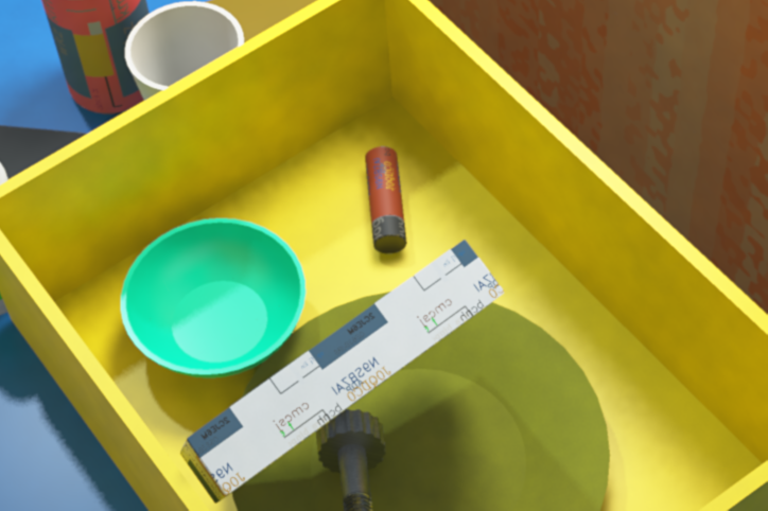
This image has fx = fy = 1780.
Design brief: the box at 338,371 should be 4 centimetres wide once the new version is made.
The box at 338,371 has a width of 3 centimetres.
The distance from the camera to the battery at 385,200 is 111 centimetres.
